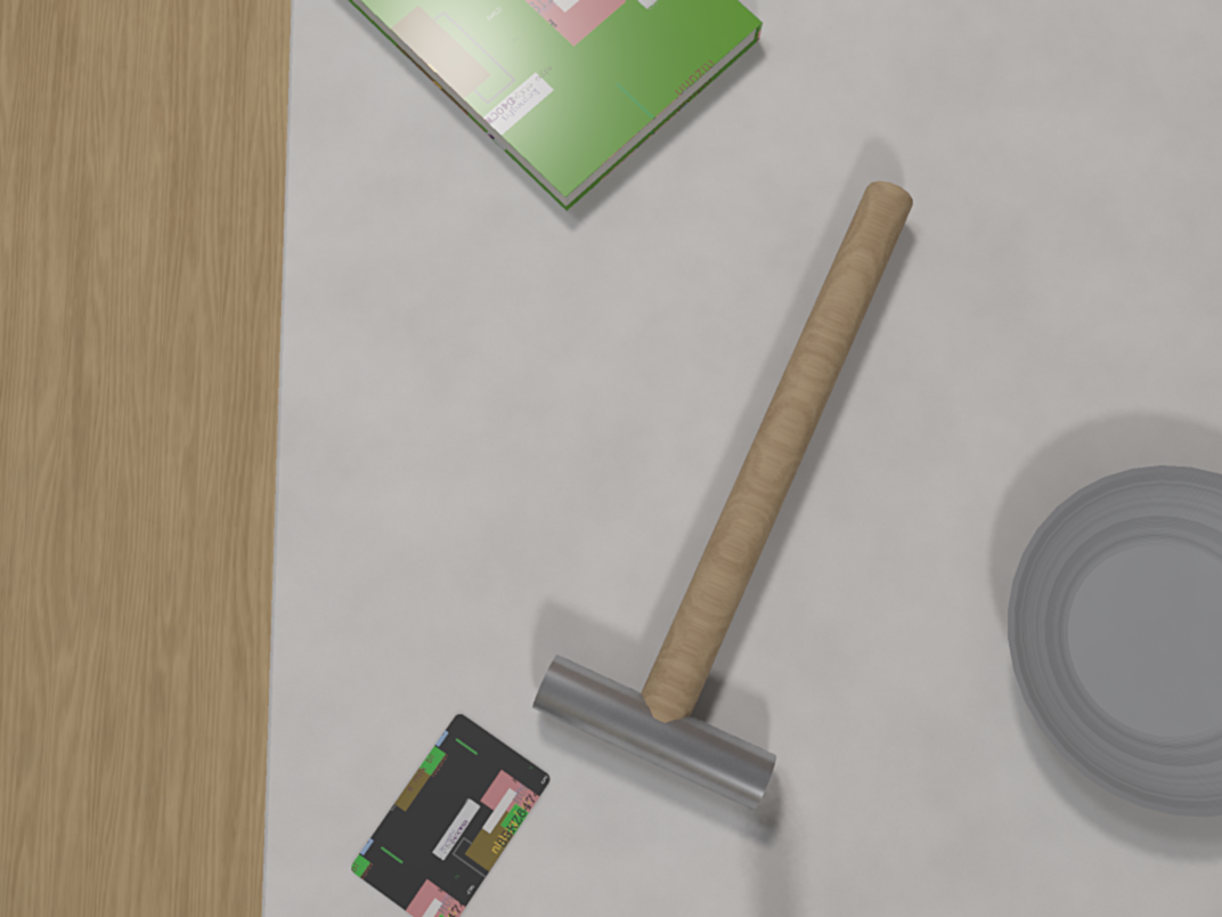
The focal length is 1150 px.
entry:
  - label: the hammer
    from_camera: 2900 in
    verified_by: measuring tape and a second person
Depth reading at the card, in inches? 20.9 in
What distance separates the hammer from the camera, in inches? About 21 in, going by the photo. Is 2900 in a typo?
